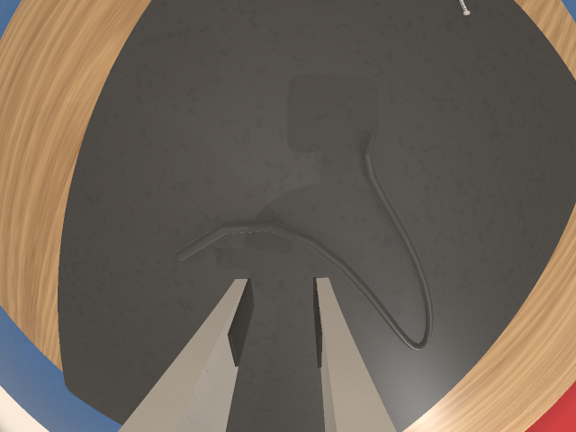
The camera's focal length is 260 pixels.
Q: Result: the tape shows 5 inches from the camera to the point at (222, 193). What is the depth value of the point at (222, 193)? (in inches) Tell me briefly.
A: The camera depth at the point at (222, 193) is 5 inches.
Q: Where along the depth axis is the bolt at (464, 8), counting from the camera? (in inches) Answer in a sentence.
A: The camera is separated from the bolt at (464, 8) by 4 inches.
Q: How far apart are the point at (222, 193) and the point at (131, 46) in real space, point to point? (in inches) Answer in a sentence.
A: Measured in 3D, the distance from the point at (222, 193) to the point at (131, 46) is 4 inches.
